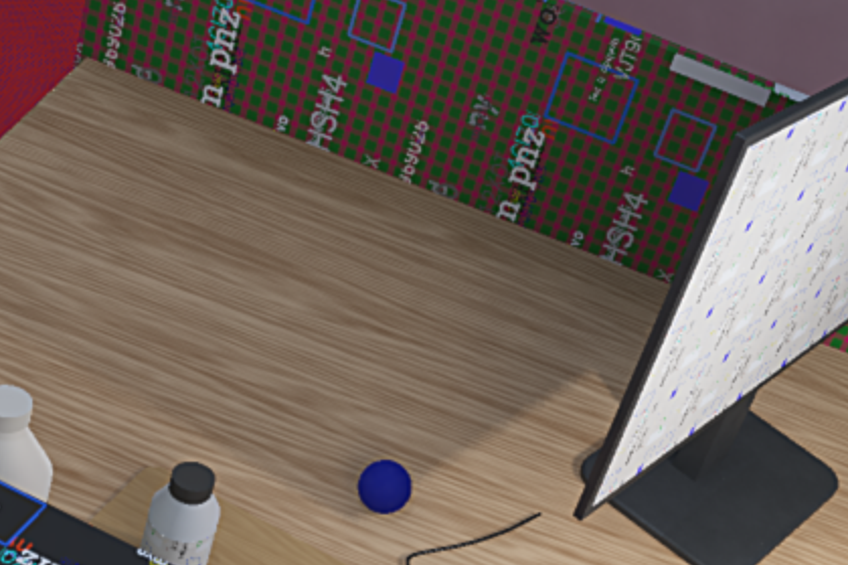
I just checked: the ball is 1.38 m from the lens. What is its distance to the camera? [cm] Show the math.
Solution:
Distance ≈ 138.0 cm (given)
So the depth is 138.0 cm.
